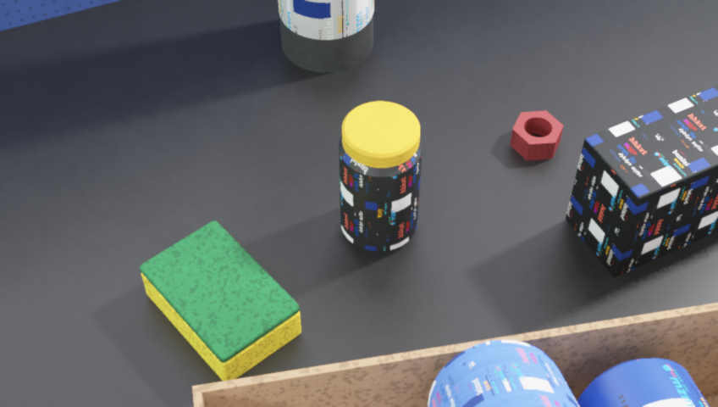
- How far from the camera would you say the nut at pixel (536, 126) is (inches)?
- approximately 35.5 in
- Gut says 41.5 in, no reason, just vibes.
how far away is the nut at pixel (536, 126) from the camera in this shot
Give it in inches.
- approximately 35.5 in
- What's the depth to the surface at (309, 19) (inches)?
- approximately 36 in
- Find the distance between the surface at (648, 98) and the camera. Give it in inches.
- approximately 36.9 in
